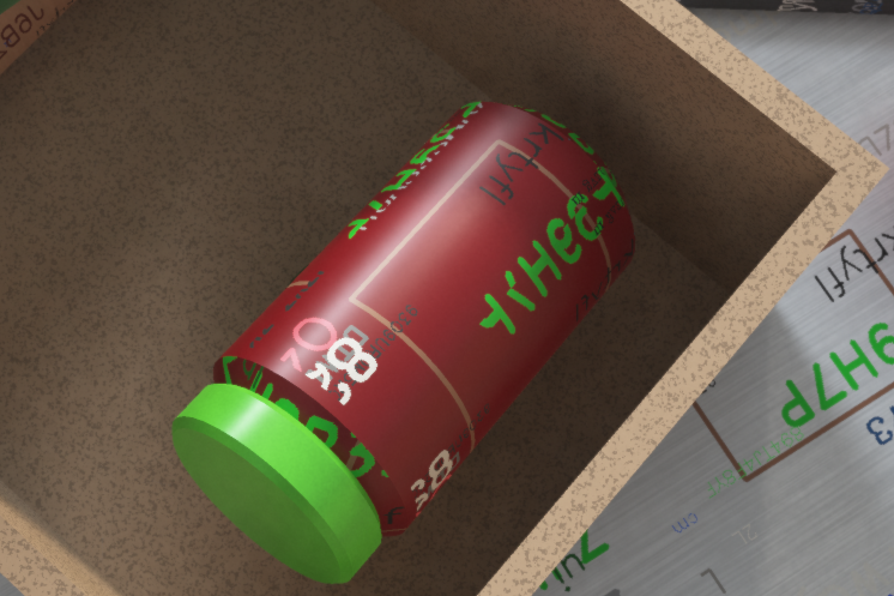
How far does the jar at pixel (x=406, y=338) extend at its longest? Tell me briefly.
13 centimetres or so.
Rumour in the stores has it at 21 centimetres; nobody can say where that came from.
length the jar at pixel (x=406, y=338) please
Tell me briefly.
Looks like 13 centimetres.
